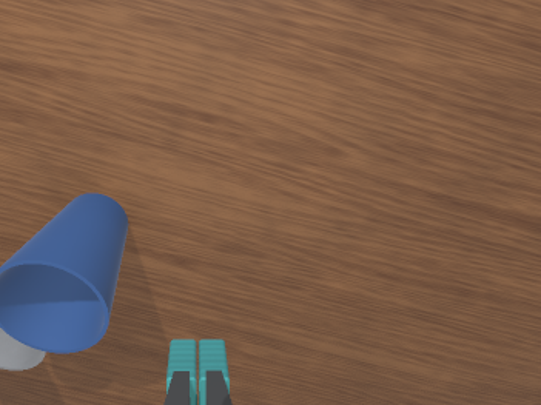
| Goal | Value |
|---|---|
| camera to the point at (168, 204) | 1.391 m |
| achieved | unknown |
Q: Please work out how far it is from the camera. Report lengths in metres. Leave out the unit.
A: 0.33
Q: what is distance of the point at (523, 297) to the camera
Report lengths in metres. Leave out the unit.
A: 0.421
